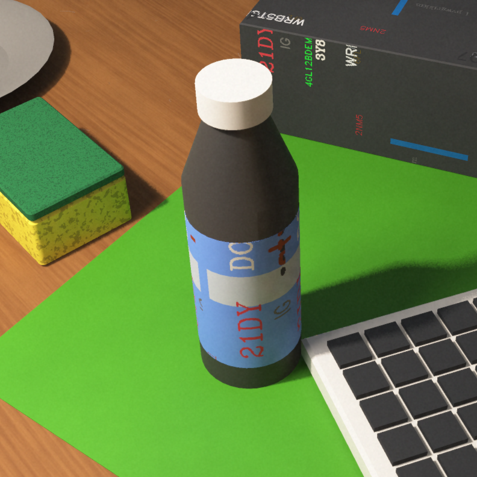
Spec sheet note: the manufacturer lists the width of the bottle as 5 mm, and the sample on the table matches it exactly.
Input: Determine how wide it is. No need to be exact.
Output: I think there's been a mix-up: it looks like 5 cm, not 5 mm.
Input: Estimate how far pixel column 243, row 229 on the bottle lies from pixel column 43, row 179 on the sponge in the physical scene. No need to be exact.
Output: approximately 17 cm
